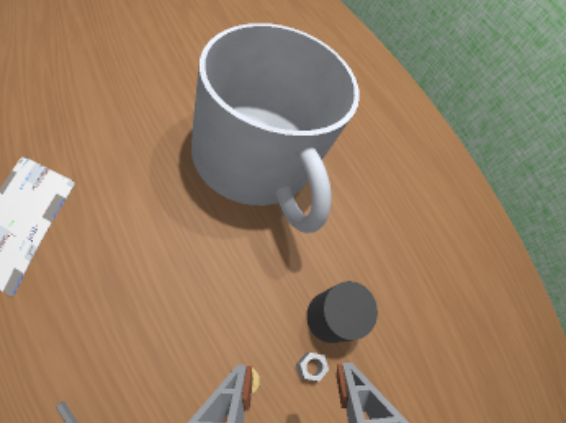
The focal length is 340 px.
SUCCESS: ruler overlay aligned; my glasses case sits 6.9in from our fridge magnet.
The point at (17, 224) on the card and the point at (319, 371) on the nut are 8in apart.
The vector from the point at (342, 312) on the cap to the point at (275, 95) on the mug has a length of 6in.
